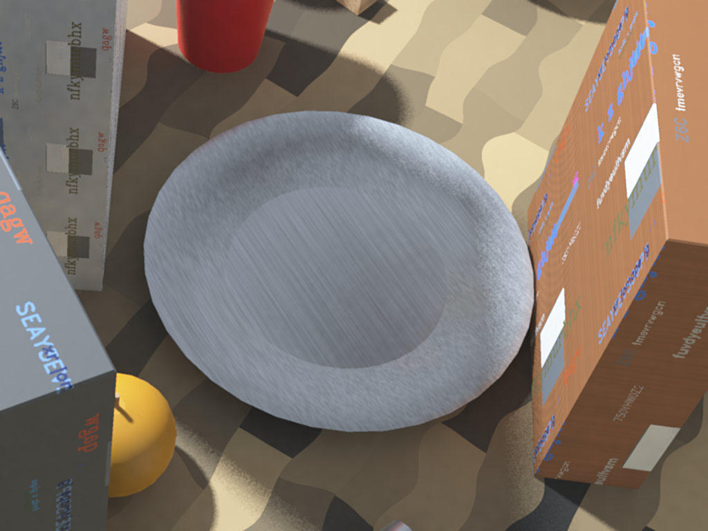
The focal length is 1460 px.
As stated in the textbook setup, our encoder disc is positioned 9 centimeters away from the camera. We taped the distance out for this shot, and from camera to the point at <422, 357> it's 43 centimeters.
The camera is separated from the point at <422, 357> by 43 centimeters.
